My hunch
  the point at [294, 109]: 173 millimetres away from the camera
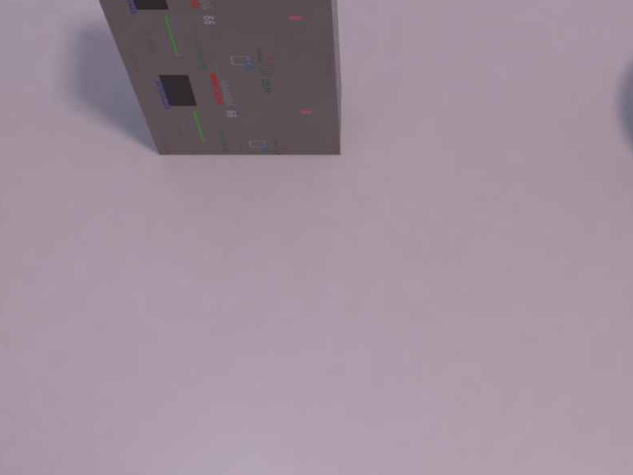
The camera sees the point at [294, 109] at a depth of 570 millimetres.
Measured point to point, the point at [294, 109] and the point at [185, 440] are 164 millimetres apart.
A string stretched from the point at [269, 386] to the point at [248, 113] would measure 131 millimetres.
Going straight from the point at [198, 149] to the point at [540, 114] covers 178 millimetres.
